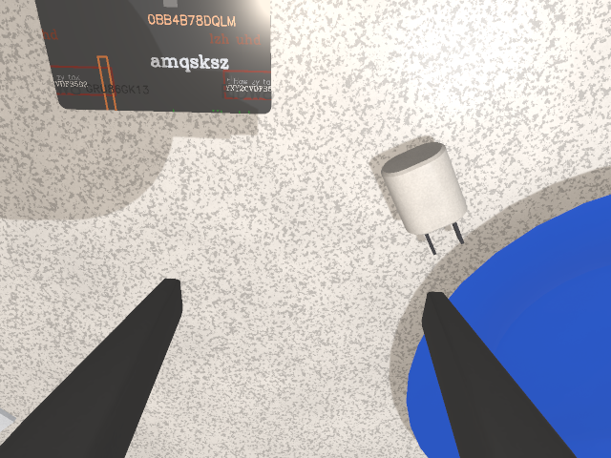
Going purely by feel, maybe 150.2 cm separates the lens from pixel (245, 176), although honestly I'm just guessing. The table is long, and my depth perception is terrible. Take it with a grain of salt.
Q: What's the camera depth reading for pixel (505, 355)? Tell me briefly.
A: Approximately 24.2 cm.
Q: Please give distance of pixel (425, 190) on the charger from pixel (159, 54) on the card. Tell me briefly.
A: Roughly 11.6 cm.
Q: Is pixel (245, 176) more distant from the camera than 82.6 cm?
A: No.
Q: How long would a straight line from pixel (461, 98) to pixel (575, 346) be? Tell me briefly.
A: Roughly 15 cm.
